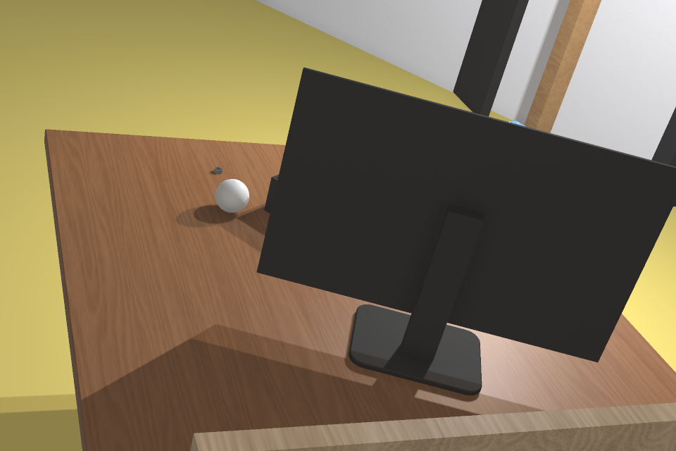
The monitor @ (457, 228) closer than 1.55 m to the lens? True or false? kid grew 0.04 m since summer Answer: True
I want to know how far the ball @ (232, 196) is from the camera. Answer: Approx. 1.69 m
